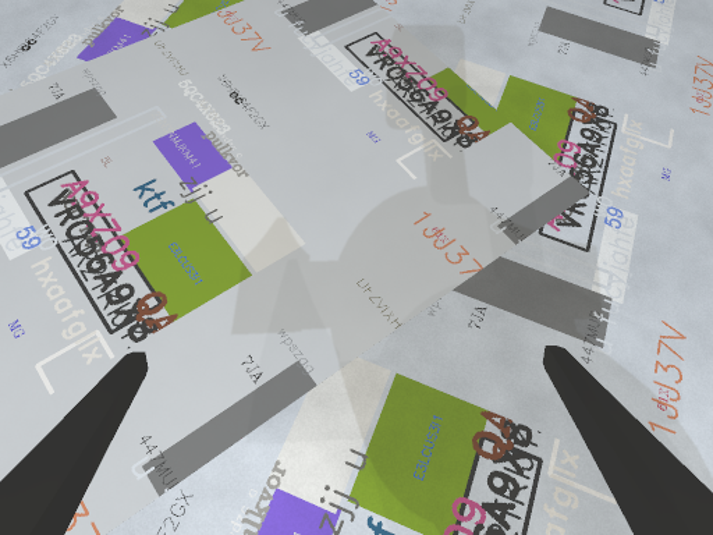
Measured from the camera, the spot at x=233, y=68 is 30.1 cm away.
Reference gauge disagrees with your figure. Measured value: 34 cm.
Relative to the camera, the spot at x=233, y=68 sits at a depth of 34 cm.
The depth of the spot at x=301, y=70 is 34.4 cm.
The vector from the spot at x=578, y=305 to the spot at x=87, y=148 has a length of 26.5 cm.
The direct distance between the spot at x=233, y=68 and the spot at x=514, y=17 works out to 19.3 cm.
